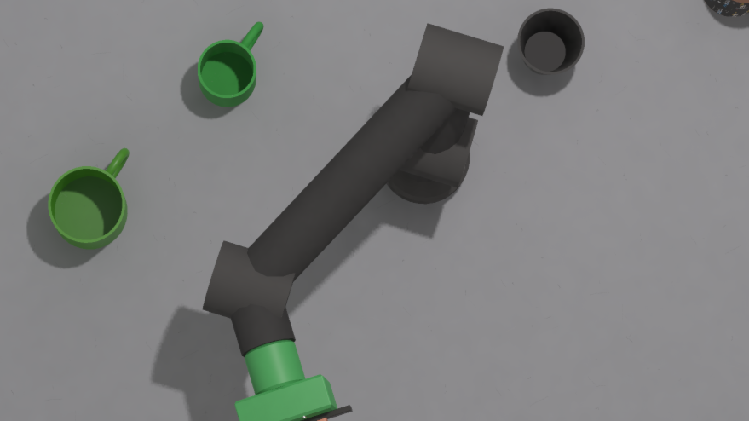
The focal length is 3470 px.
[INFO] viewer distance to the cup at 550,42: 3.96 m
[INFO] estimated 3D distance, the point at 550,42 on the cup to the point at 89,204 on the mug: 0.56 m
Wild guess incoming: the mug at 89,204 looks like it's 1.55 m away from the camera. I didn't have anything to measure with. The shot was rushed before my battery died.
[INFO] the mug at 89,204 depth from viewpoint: 3.93 m
